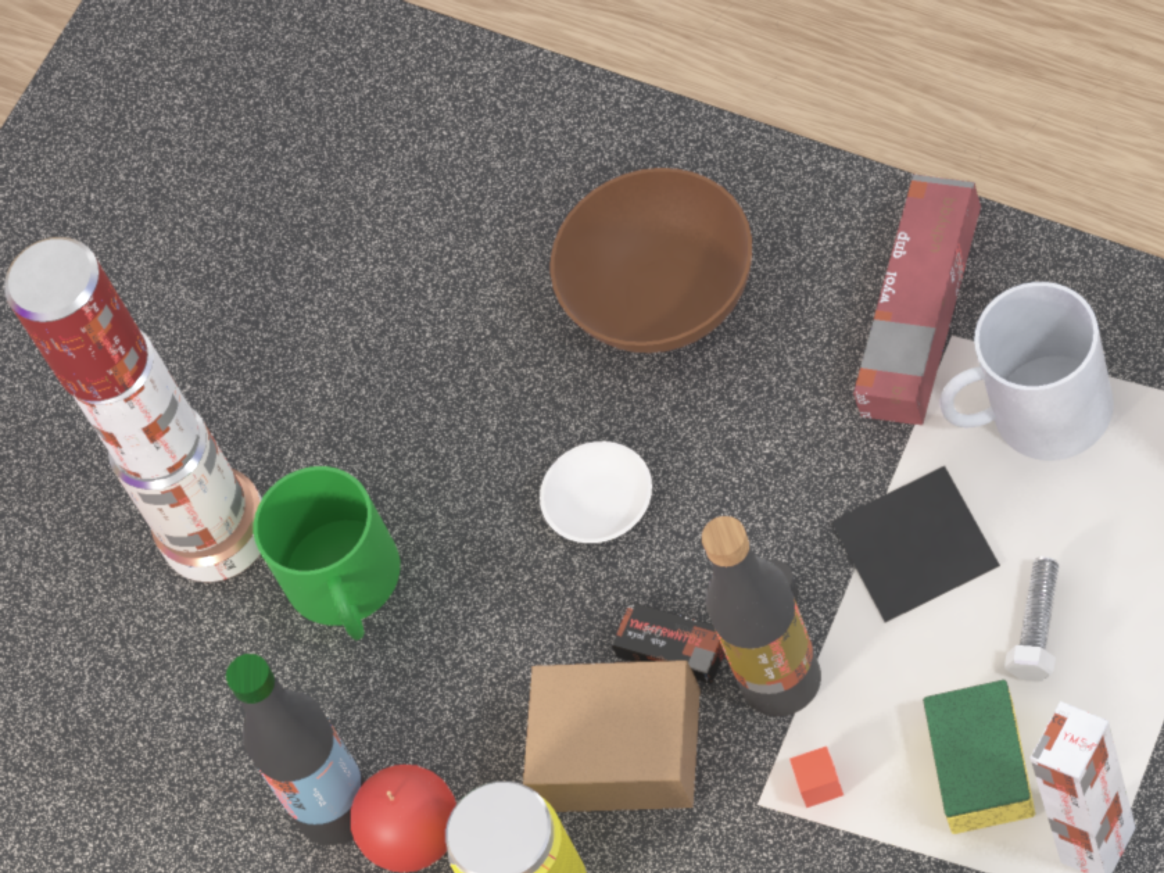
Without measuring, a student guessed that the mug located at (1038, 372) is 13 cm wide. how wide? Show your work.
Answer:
Distance ~ 318.4 cm
Edges: (976, 341), (1111, 399)
Span in pixels = sqrt((1111 - 976)**2 + (399 - 341)**2) = 147 px
Focal length ~ 4360 px
True span = distance * span in pixels / focal length = 318.4 * 147 / 4360 = 10.7 cm
